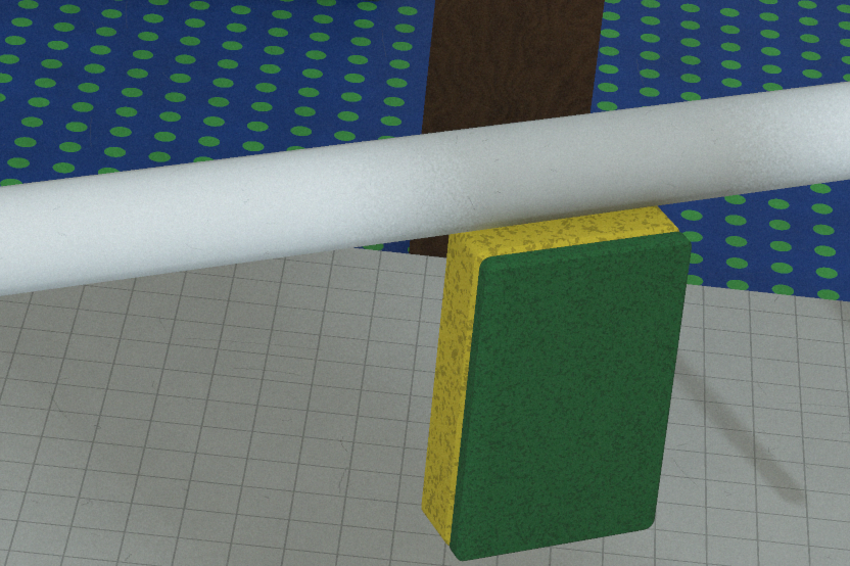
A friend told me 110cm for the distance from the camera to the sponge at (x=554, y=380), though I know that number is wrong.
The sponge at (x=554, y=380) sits 95.3cm from the camera.
